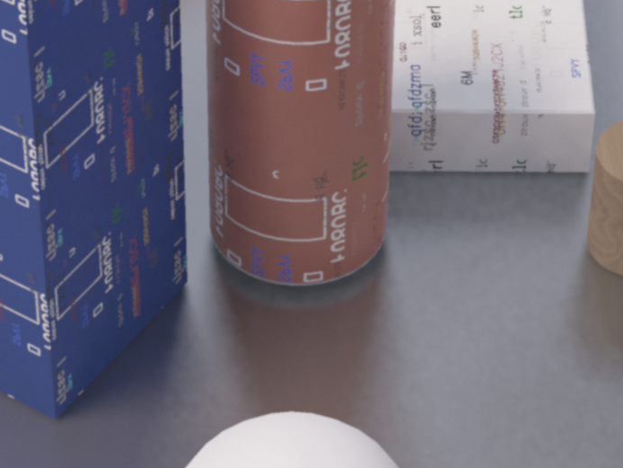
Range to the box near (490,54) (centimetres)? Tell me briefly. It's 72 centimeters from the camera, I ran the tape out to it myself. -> Depth: 72 cm.
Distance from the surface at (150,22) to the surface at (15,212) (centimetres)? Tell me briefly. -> It comes to 5 cm.
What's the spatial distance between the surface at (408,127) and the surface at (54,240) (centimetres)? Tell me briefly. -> It comes to 11.9 cm.
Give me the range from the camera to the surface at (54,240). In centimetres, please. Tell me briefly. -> 62.4 cm from the camera.
